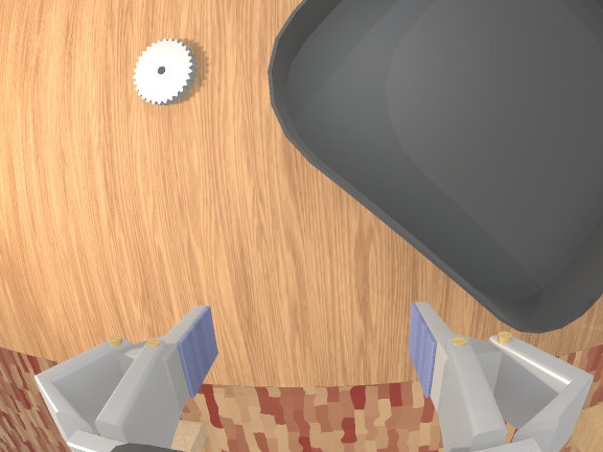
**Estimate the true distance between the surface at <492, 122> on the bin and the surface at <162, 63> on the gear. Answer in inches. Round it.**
~10 inches

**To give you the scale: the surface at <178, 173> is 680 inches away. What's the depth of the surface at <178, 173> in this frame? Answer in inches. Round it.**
I think there's been a mix-up: it looks like 10 inches, not 680 inches.

